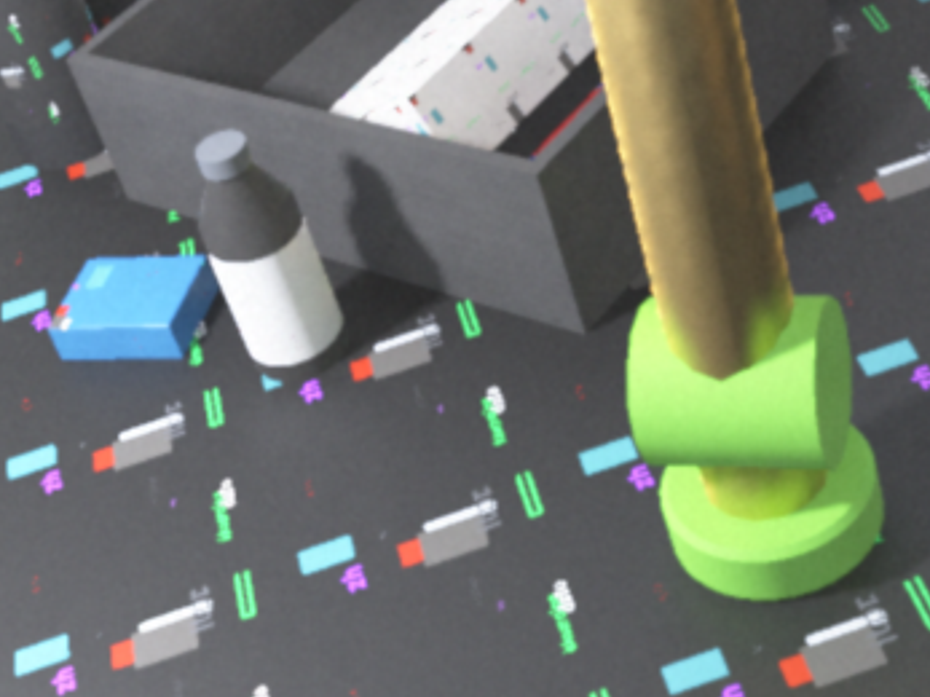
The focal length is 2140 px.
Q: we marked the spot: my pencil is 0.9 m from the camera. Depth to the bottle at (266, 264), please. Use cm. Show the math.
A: Physical size ≈ 5.8 cm
Edge pixels: (217, 274), (309, 237)
Size in pixels = √((309 − 217)² + (274 − 237)²) = 99 px
Depth = focal length × physical size / size in pixels = 2140 × 5.8 / 99 = 125.4 cm
